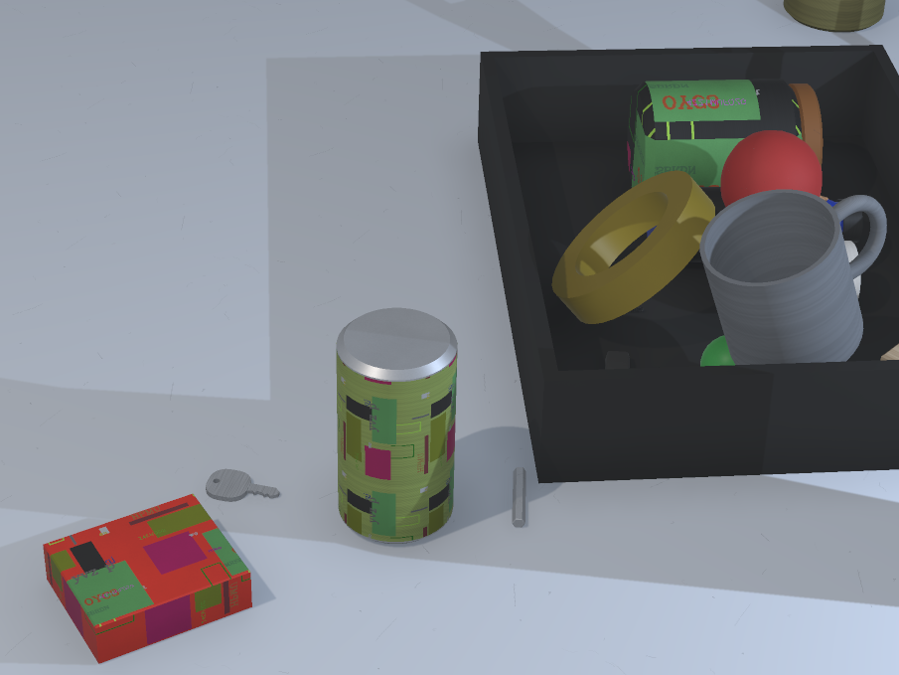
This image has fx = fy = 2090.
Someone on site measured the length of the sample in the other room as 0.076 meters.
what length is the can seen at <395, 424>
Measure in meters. 0.133
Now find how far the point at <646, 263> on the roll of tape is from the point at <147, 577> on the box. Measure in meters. 0.369
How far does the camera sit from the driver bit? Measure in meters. 1.206
